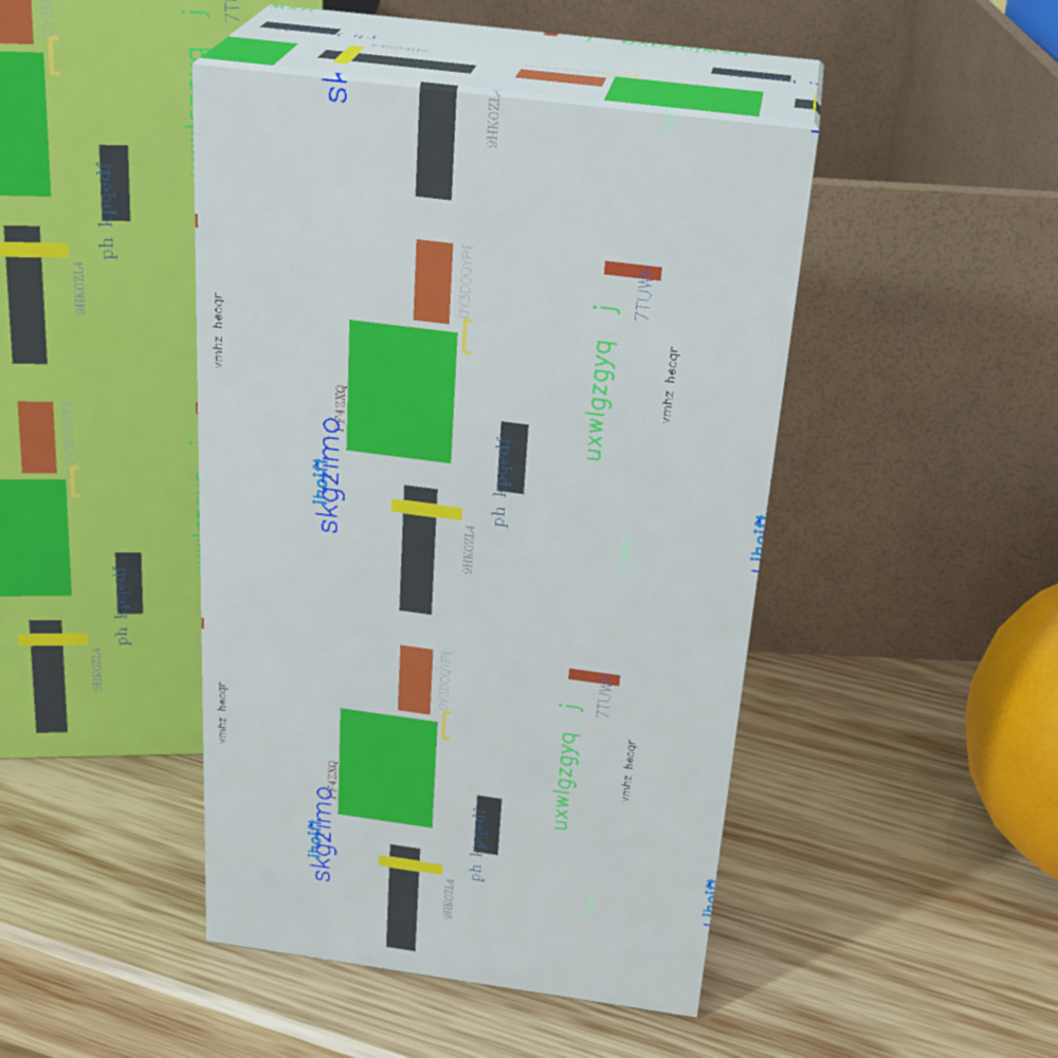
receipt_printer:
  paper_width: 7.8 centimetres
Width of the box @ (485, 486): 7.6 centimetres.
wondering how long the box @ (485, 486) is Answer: 14 centimetres
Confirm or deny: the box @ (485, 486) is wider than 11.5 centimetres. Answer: no
